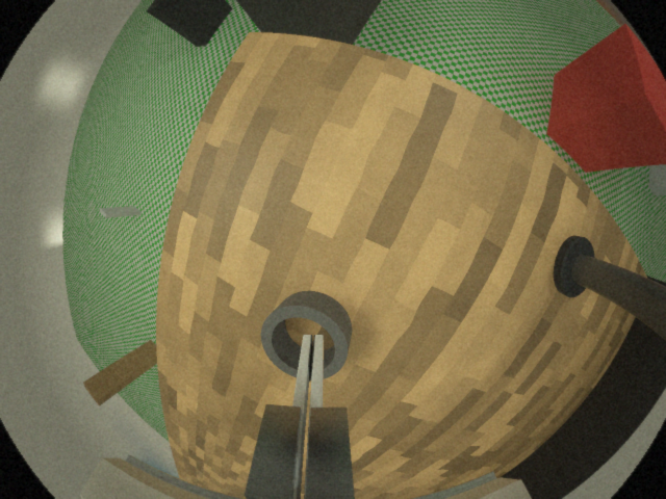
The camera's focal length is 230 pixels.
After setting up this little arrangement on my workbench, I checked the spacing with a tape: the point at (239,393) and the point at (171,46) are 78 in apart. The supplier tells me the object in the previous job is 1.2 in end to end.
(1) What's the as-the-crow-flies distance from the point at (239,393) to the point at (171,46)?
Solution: 78 in.
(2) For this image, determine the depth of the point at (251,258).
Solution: 8.5 in.
